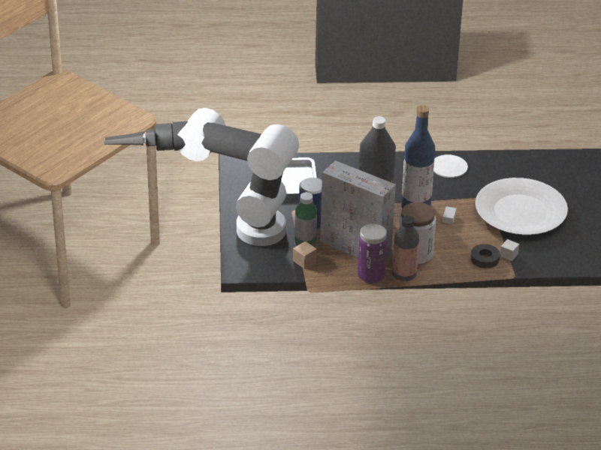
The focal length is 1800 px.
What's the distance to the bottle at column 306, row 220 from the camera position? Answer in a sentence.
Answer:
The distance from the camera to the bottle at column 306, row 220 is 4.39 metres.
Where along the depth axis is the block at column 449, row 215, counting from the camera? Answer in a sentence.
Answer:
Seen from the camera, the block at column 449, row 215 lies at a depth of 4.52 metres.
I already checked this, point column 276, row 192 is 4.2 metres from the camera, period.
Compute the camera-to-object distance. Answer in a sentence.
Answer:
In camera coordinates, point column 276, row 192 has a depth of 4.2 metres.
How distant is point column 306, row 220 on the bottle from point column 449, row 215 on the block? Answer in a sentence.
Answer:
Taking depth into account, point column 449, row 215 on the block and point column 306, row 220 on the bottle are 0.37 metres apart.
